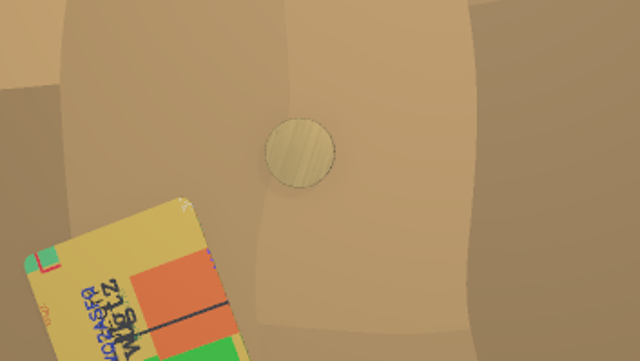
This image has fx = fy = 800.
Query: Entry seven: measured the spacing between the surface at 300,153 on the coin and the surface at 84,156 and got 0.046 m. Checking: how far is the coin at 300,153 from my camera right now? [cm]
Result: 15.9
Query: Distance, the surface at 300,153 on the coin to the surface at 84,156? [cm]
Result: 4.6
